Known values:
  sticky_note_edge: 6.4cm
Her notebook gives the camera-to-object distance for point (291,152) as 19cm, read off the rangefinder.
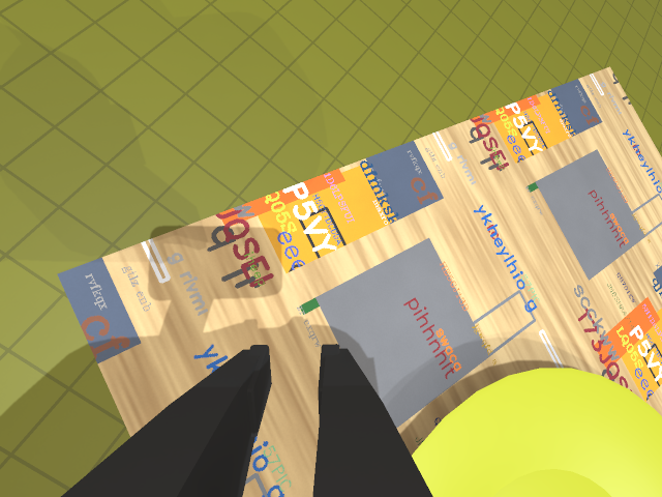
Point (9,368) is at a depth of 13cm.
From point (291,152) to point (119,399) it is 14cm.
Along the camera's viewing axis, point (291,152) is 19cm out.
